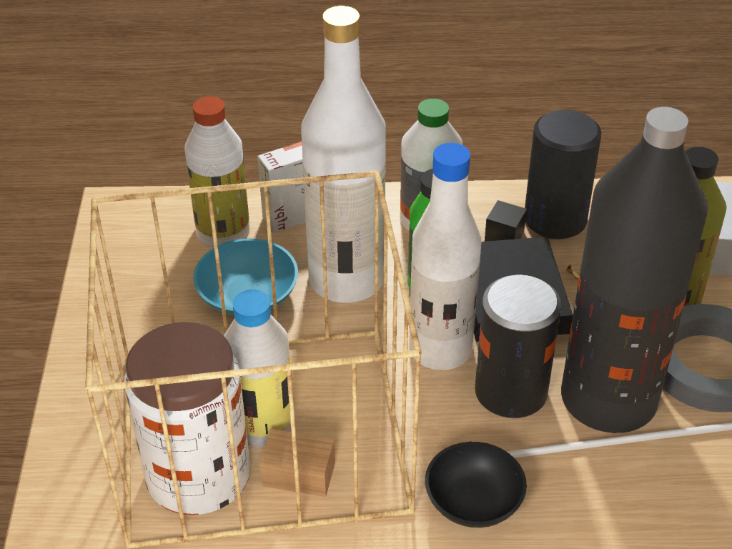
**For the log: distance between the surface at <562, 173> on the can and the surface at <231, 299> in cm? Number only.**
34.6

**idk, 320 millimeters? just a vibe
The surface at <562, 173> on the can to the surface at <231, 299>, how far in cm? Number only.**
34.6

